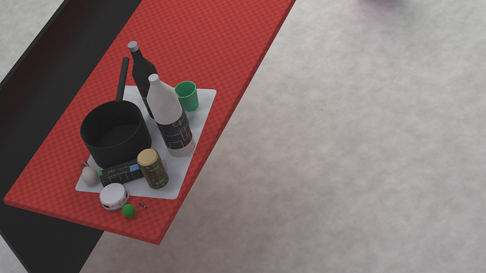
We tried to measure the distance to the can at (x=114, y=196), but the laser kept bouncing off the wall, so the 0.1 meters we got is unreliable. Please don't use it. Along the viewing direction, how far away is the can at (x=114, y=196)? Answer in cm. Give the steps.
True size ~ 8.2 cm
Edges: (102, 203), (126, 190)
Size in pixels = sqrt((126 - 102)**2 + (203 - 190)**2) = 27 px
Focal length ~ 890 px
Depth = focal length * true size / size in pixels = 890 * 8.2 / 27 = 270.3 cm
